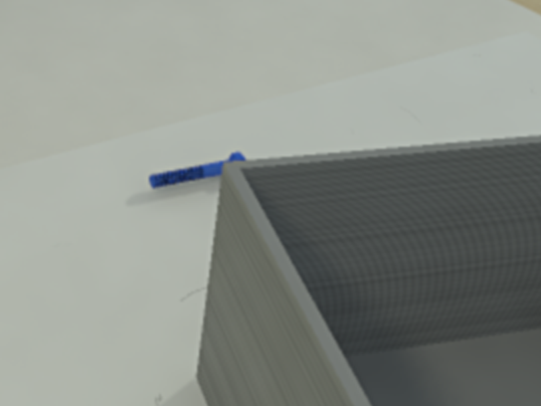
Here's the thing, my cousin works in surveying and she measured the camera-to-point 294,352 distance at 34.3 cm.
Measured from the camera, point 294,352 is 34.3 cm away.
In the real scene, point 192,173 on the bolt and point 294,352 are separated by 22.8 cm, point to point.
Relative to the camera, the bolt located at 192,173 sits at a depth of 55.8 cm.
